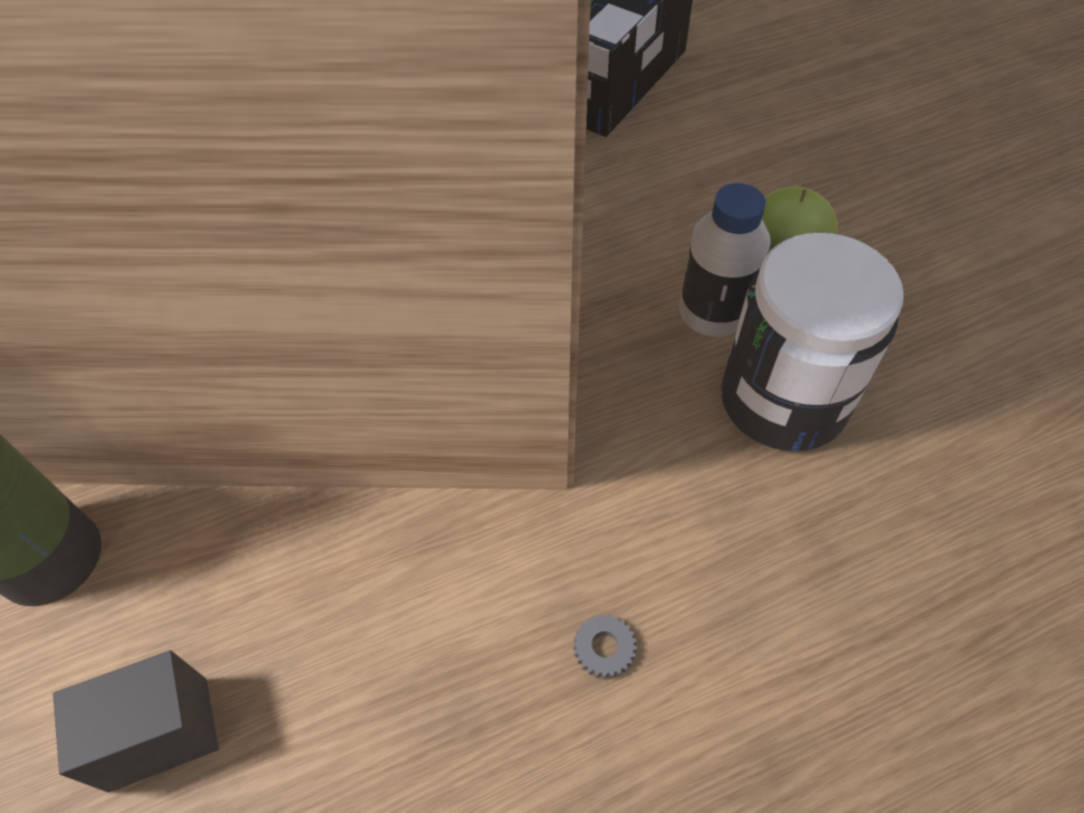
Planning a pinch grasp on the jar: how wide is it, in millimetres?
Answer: Approximately 78 millimeters
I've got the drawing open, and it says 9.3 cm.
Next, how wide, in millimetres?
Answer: 93 millimeters
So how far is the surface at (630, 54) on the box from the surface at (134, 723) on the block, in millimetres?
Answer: Approximately 662 millimeters
